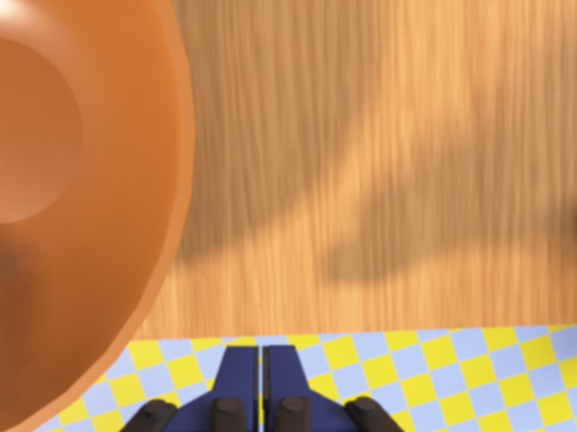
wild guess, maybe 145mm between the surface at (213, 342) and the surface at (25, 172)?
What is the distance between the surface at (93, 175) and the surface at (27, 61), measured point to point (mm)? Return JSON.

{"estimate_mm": 43}

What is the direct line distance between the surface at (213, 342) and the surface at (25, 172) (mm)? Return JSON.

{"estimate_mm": 87}

